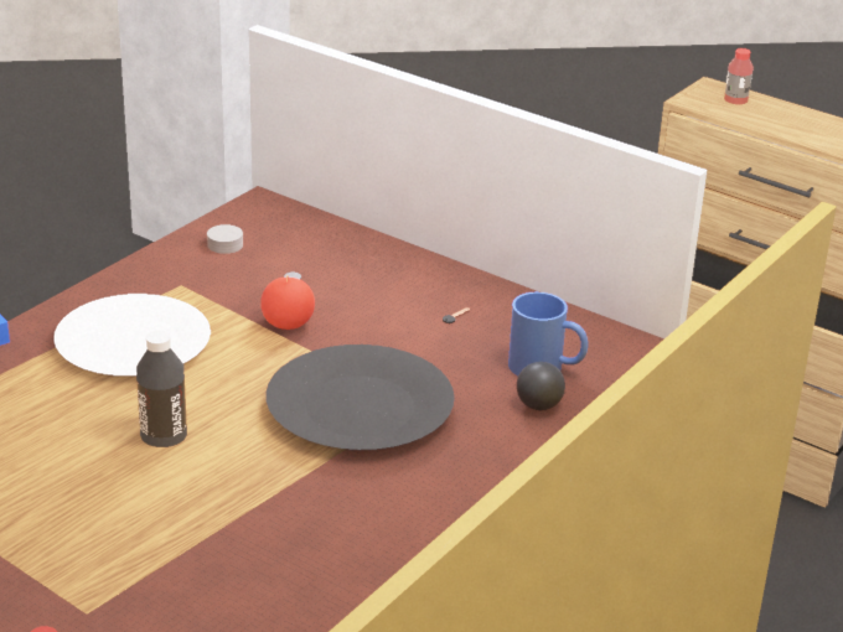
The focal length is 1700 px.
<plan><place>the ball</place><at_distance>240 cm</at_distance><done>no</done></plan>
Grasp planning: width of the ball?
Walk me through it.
Depth ≈ 220.5 cm
Endpoints: (516, 386), (564, 386)
Span in pixels = 564 - 516 = 48 px
True span = depth * span in pixels / focal length = 220.5 * 48 / 1700 = 6.2 cm
